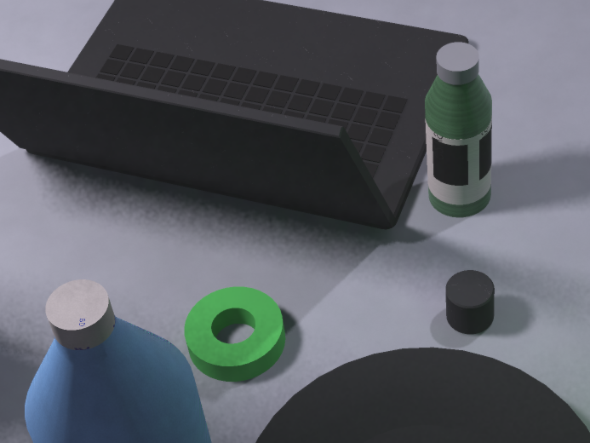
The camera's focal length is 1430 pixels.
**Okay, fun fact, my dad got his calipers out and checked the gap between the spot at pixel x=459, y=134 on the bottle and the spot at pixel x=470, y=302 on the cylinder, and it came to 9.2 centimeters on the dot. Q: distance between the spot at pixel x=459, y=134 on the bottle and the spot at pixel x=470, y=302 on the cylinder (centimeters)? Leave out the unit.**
9.2

